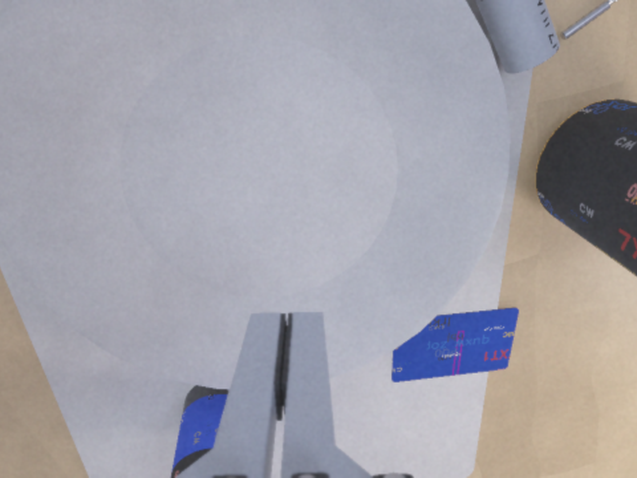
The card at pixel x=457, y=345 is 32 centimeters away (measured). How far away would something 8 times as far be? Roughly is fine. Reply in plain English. It works out to 256 centimeters.
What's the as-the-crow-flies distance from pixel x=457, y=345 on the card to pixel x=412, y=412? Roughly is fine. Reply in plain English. The straight-line distance between pixel x=457, y=345 on the card and pixel x=412, y=412 is 7 centimeters.
